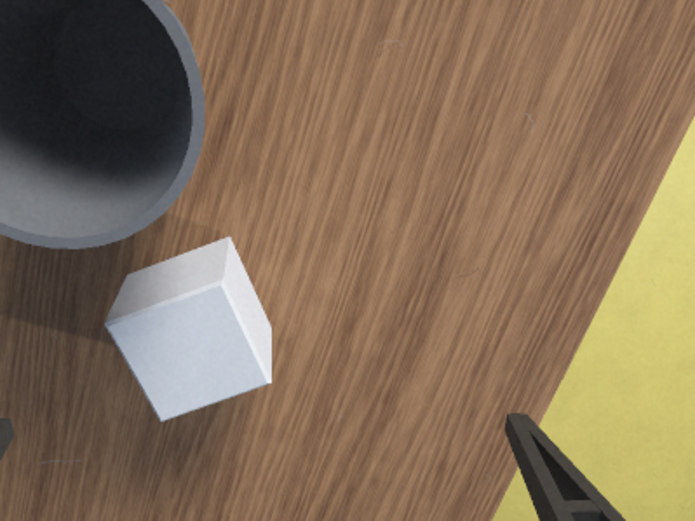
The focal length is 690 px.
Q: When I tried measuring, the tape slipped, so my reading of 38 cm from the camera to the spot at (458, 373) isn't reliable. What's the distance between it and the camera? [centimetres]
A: 29.5
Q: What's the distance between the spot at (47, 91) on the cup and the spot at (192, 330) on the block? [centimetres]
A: 9.1
